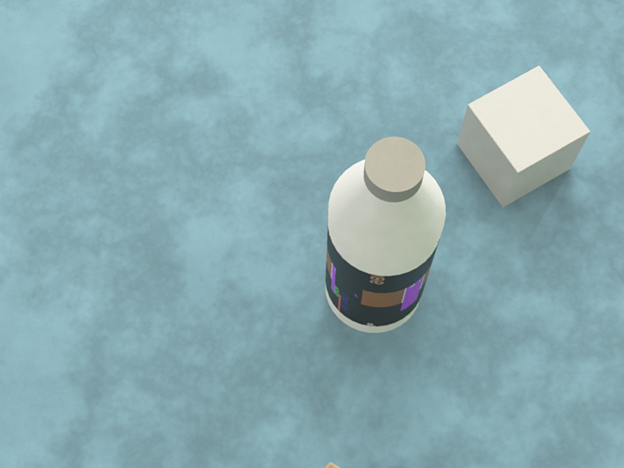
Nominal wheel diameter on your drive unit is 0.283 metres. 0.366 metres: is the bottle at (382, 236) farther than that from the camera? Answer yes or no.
Yes
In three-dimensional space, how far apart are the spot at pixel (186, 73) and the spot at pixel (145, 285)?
Close to 0.161 metres.
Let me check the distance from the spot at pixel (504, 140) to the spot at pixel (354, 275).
Looks like 0.151 metres.
